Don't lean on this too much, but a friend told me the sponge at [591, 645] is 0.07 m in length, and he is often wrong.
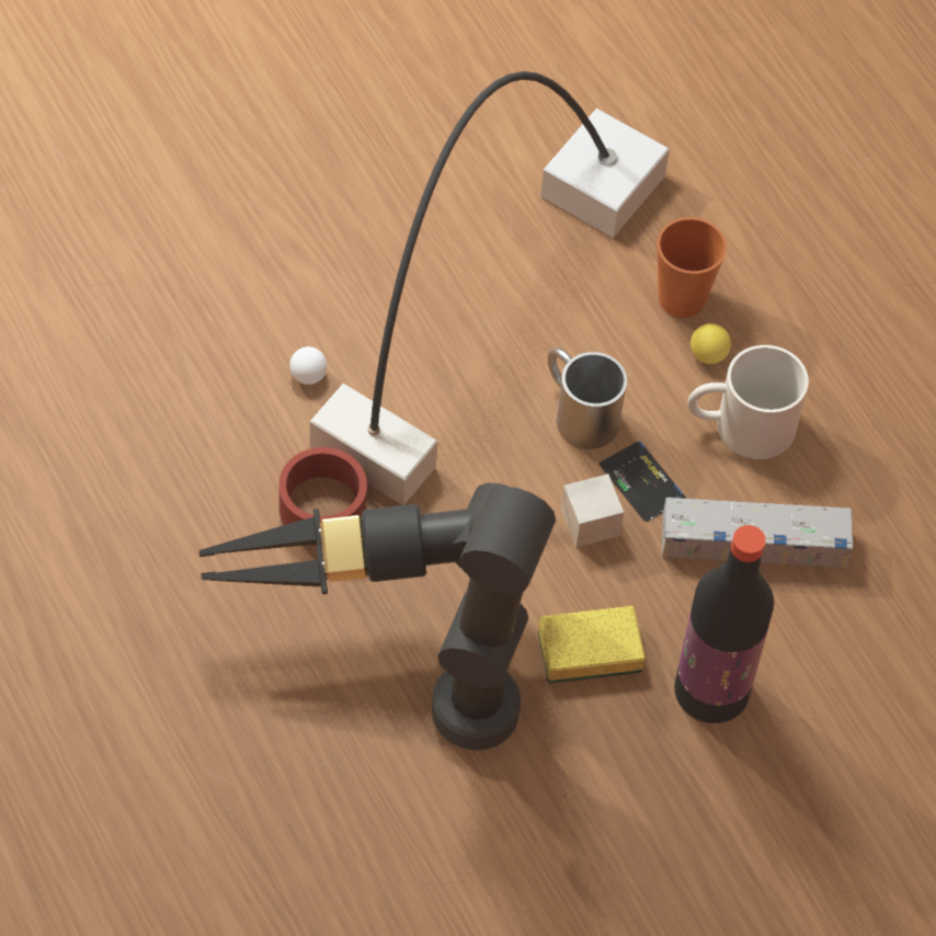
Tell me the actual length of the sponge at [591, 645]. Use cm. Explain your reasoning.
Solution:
Depth ≈ 309.8 cm
Opposite edges: (541, 650), (640, 638)
Apparent size = √((640 − 541)² + (650 − 638)²) = 100 px
Focal length ≈ 3080 px
True size = depth × apparent size / focal length = 309.8 × 100 / 3080 = 10.1 cm
